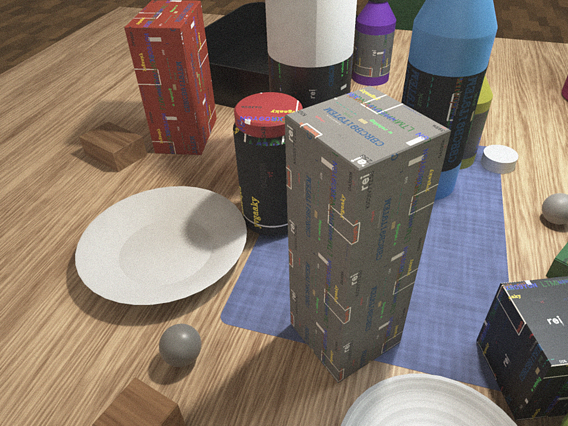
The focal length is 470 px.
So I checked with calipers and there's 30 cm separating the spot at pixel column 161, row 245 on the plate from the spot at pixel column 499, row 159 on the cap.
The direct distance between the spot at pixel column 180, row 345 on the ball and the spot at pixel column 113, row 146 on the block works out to 23.5 cm.
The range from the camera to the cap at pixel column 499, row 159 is 41.5 cm.
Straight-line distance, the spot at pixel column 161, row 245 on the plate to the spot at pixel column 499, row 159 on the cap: 30 cm.
